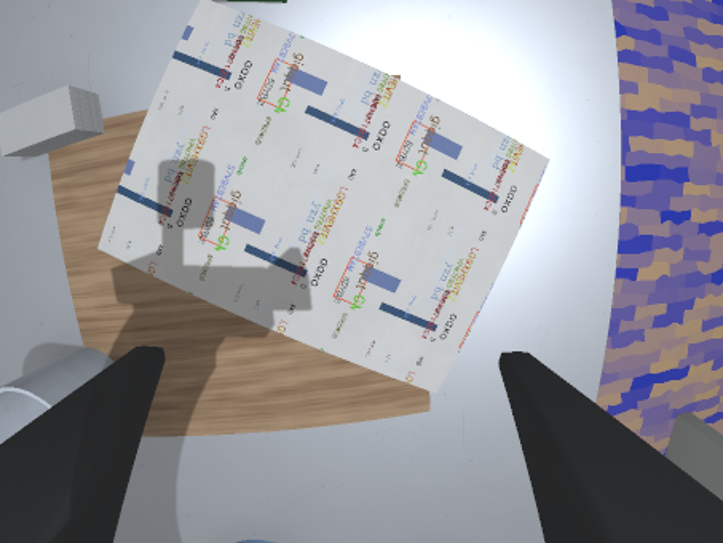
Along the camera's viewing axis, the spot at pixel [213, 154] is 31.5 centimetres out.
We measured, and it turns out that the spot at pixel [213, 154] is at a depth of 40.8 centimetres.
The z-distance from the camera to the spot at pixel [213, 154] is 40.8 centimetres.
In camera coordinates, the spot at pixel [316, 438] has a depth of 48.7 centimetres.
